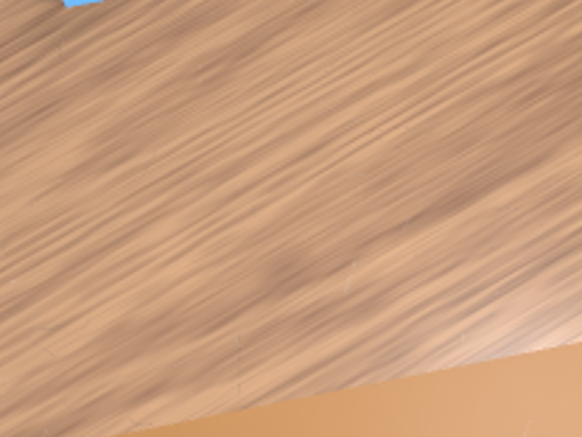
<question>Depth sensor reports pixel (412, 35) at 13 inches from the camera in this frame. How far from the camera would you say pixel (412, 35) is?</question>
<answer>Using the given value, 13 inches.</answer>
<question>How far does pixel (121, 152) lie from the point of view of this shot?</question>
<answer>It's 12.5 inches away.</answer>
